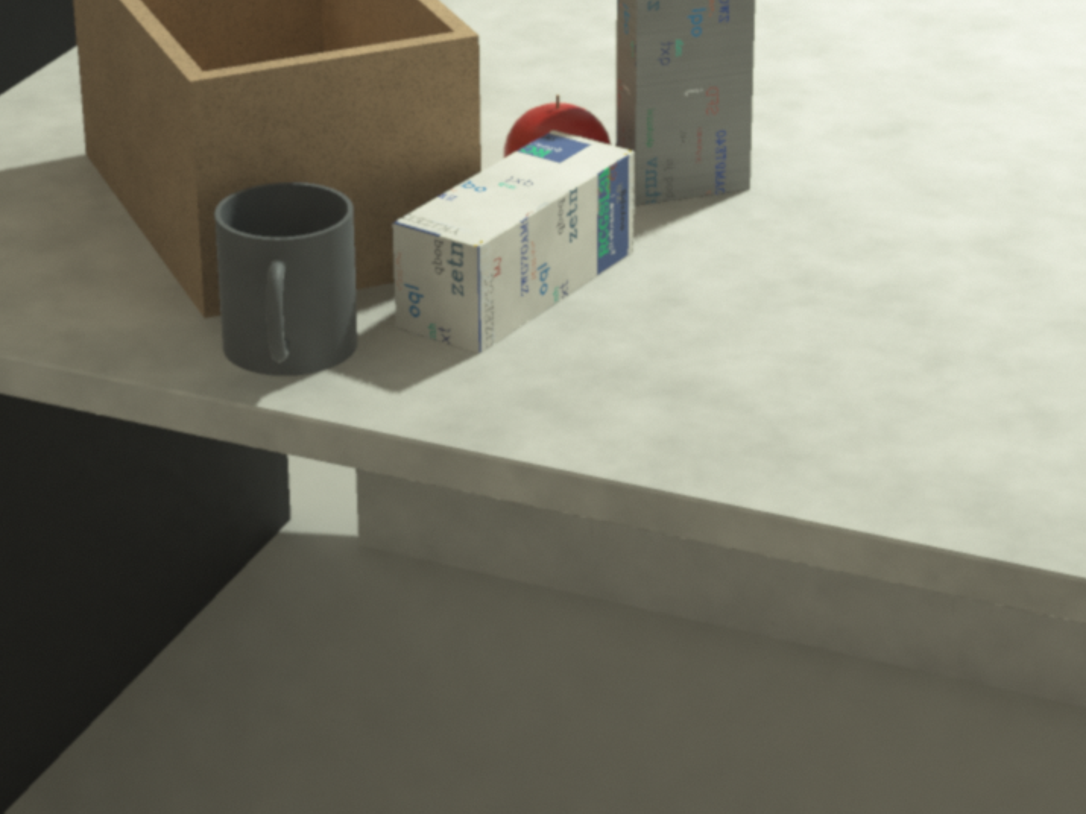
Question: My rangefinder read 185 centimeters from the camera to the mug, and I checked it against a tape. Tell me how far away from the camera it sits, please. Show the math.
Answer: Distance = 185.0 cm, as given
No estimate is needed, so the answer is 185.0 cm.
